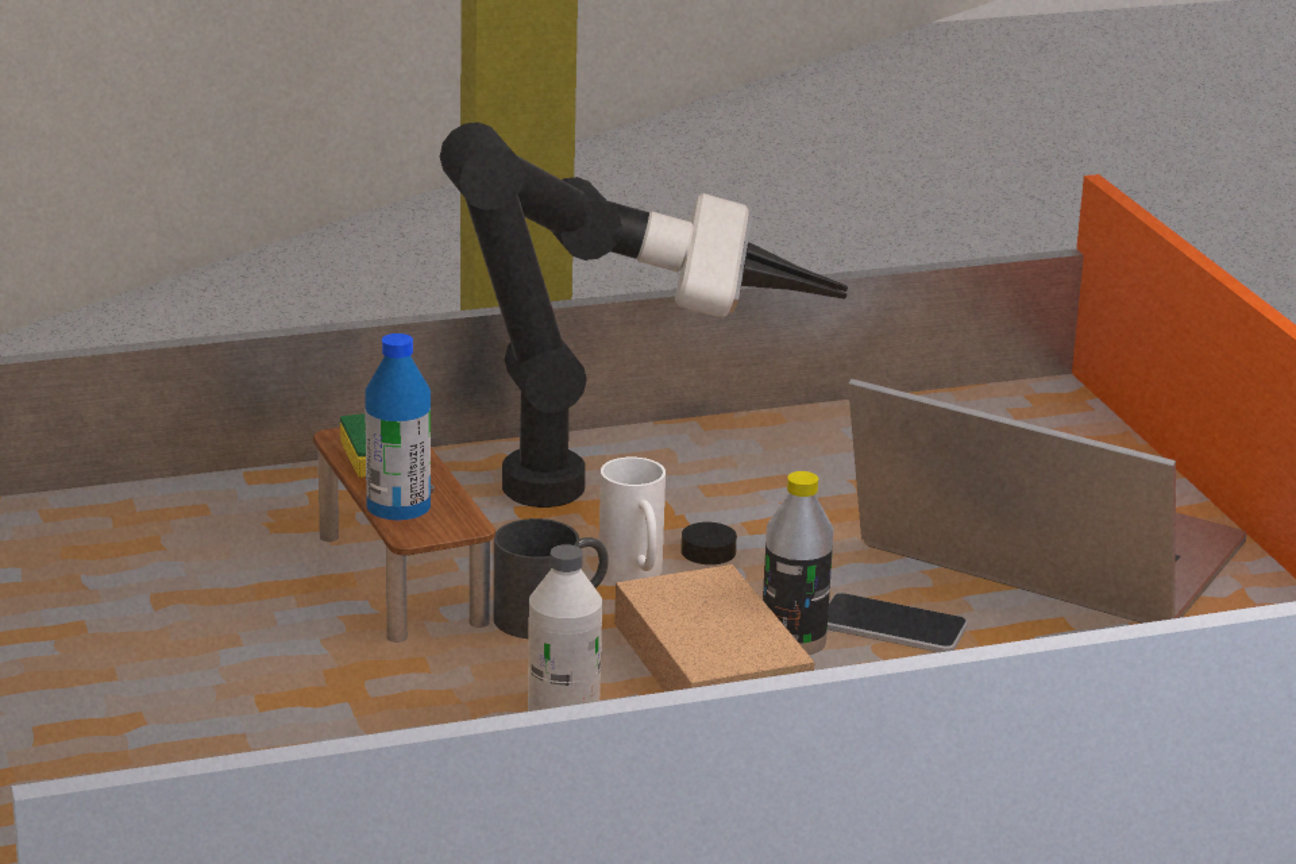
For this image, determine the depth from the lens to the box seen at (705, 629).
9.1 feet.

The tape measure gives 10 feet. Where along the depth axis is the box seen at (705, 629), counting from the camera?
10 feet.

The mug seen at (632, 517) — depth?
10.5 feet.

